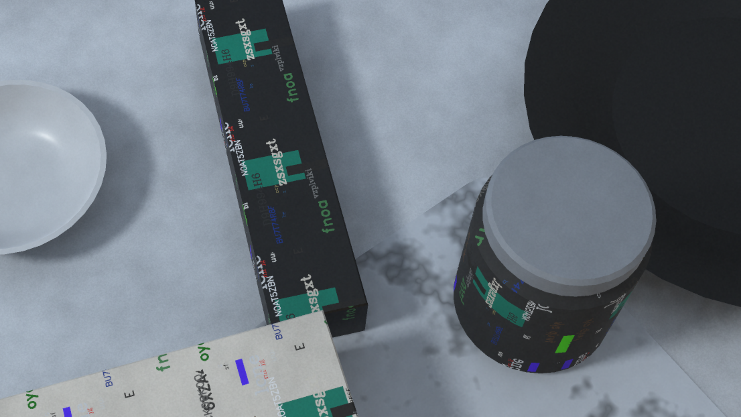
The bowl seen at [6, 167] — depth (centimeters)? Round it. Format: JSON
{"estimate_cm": 64}
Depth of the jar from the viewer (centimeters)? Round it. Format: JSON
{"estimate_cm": 50}
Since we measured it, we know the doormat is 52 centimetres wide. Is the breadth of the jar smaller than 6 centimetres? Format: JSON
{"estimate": false}
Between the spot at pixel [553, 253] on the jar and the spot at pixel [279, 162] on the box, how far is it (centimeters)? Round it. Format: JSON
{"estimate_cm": 16}
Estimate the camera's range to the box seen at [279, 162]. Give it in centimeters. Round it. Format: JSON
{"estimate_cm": 61}
